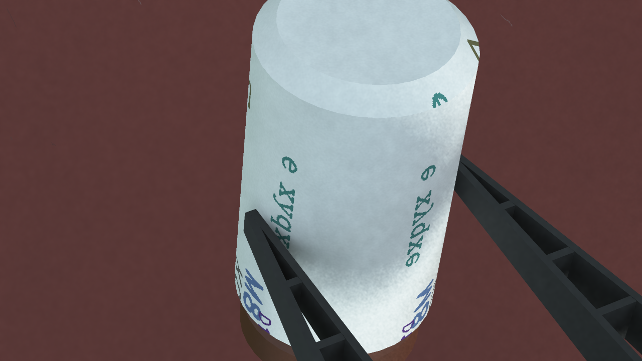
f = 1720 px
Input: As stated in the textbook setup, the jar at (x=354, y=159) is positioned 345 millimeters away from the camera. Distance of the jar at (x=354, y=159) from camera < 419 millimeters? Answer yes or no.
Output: yes
